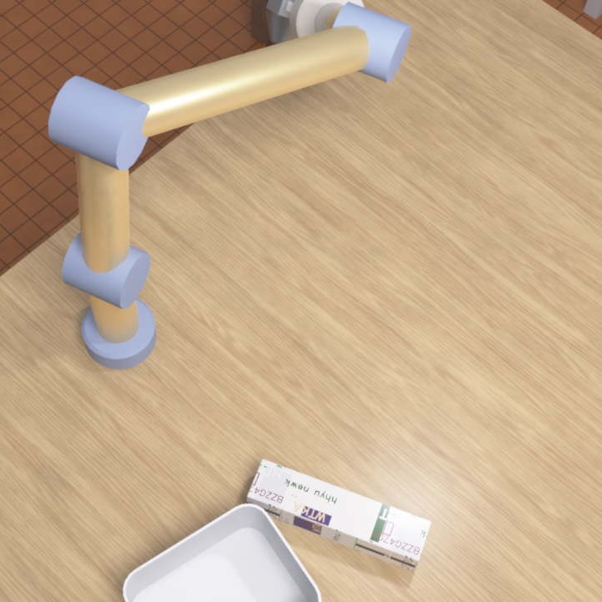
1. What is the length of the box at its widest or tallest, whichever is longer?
188mm
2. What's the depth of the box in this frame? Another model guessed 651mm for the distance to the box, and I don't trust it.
1190mm
